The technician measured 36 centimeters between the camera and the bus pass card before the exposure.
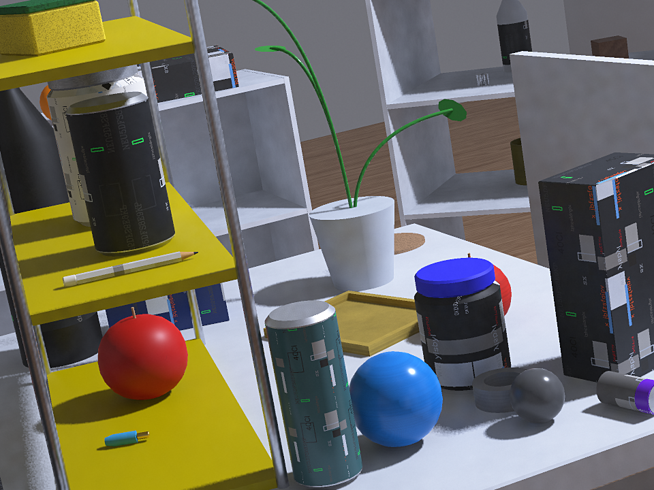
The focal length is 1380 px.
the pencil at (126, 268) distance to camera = 104 centimeters.
